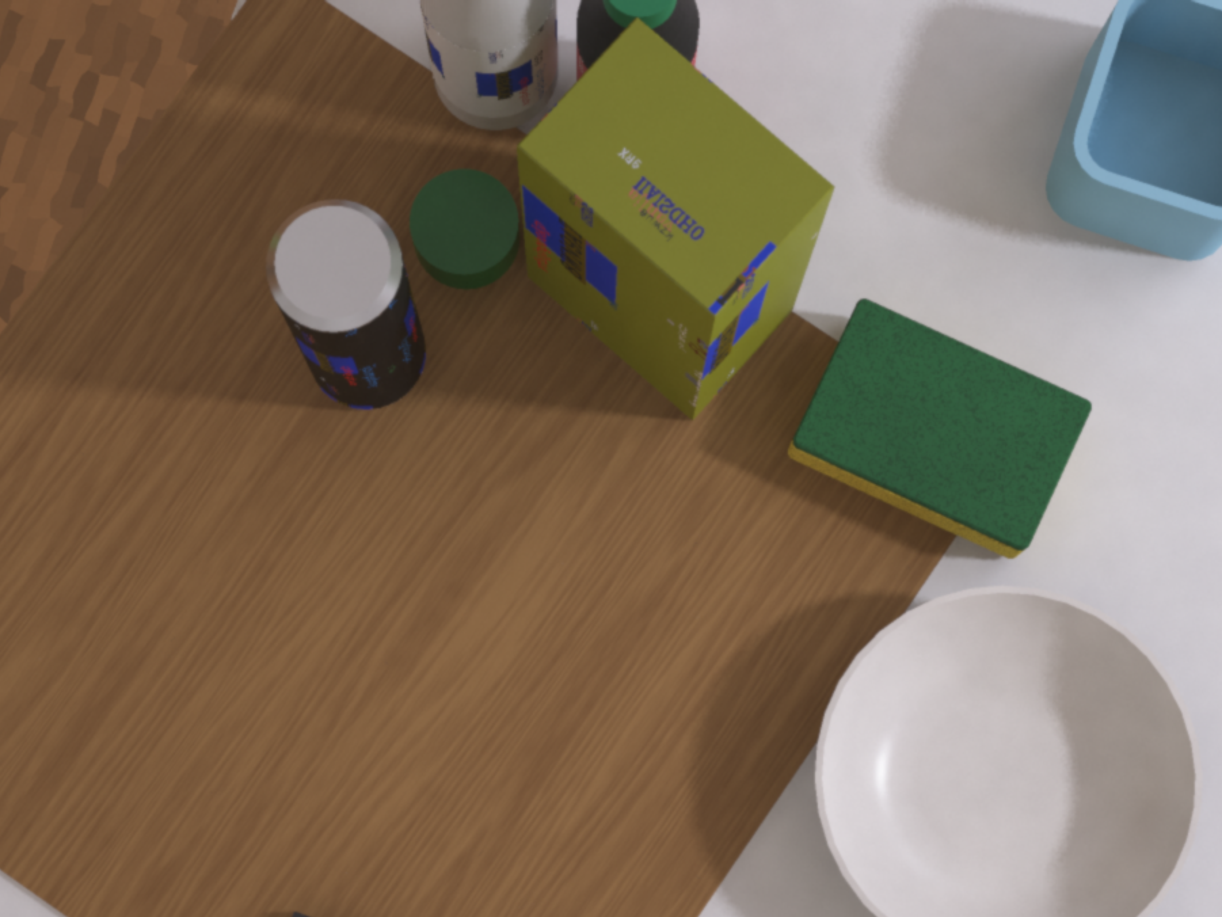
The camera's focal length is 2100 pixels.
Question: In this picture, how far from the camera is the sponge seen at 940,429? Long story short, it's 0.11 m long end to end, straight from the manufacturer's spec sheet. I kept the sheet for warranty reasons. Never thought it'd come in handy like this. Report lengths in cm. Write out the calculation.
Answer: True size = 11.0 cm (your figure)
Endpoints: (822, 376), (1057, 483)
Size in pixels = √((1057 − 822)² + (483 − 376)²) = 258 px
Depth = focal length × true size ÷ size in pixels = 2100 × 11.0 ÷ 258 = 89.5 cm
